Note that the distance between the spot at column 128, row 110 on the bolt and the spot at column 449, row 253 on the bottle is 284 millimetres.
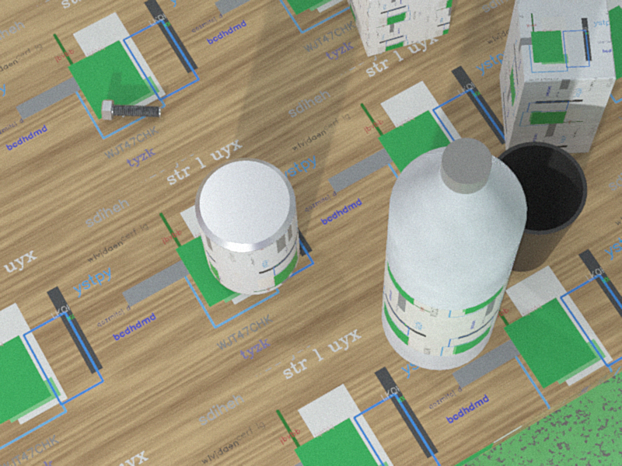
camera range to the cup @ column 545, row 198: 846 millimetres
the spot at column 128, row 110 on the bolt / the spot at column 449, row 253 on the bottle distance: 284 millimetres
